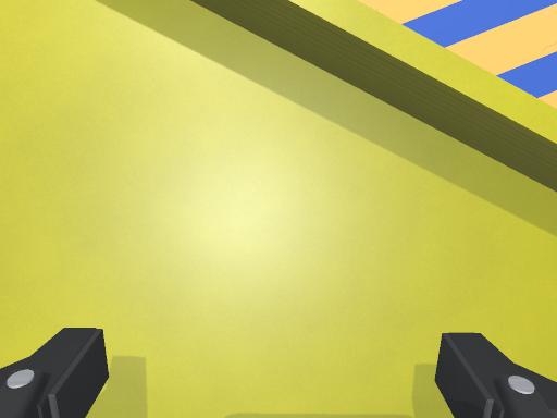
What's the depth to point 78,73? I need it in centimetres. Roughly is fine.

about 12 cm

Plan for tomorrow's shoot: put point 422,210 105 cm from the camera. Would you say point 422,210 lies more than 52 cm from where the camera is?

no

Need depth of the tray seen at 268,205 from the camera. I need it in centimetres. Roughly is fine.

about 13 cm

